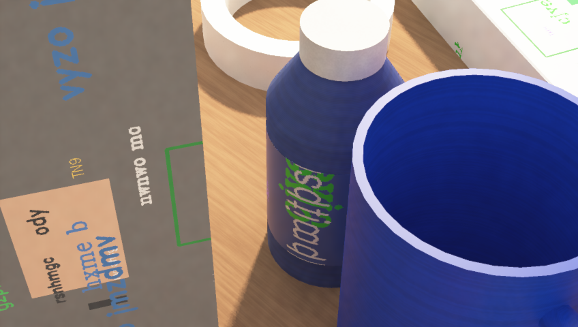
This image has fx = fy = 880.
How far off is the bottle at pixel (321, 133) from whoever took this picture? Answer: Approximately 0.302 metres.
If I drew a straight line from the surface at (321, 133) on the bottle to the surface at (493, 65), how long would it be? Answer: They're about 0.161 metres apart.
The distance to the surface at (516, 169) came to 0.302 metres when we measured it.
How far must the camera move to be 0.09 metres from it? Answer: That would be 0.212 metres.
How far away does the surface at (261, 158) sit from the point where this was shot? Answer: 0.41 metres from the camera.
